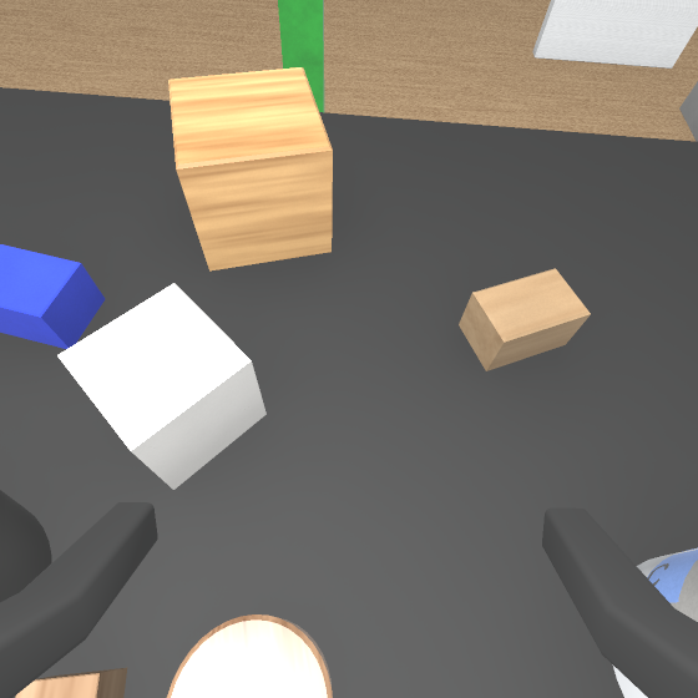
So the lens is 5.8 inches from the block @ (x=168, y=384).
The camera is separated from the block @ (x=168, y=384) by 5.8 inches.
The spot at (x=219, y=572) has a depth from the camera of 6.3 inches.
